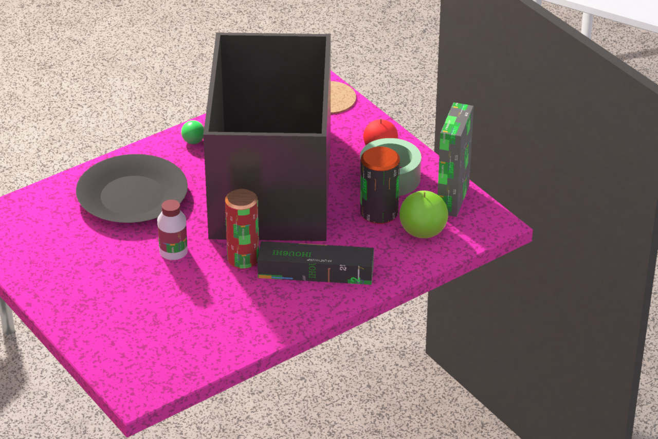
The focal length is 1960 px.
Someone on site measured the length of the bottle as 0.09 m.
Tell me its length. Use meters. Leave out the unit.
0.09

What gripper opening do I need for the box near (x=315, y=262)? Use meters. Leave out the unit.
0.05

